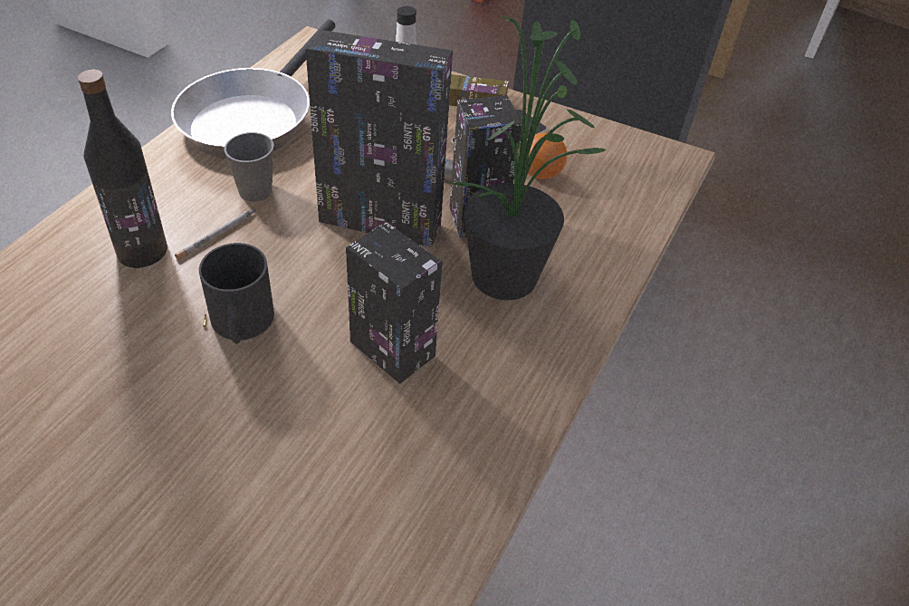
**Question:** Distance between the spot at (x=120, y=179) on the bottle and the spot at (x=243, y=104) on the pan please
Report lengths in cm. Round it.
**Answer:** 45 cm

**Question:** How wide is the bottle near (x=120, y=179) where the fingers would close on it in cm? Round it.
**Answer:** 7 cm

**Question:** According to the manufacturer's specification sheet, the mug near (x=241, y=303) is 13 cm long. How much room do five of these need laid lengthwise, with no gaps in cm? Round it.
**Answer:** 65 cm

